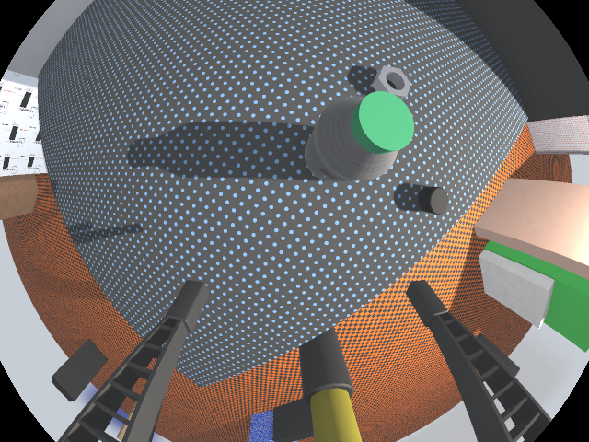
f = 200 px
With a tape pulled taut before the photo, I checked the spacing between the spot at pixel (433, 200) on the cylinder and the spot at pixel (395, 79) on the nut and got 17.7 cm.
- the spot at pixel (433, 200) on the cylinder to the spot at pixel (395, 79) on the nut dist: 17.7 cm
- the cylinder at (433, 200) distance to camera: 22.4 cm
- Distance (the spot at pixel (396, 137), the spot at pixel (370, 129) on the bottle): 1.6 cm
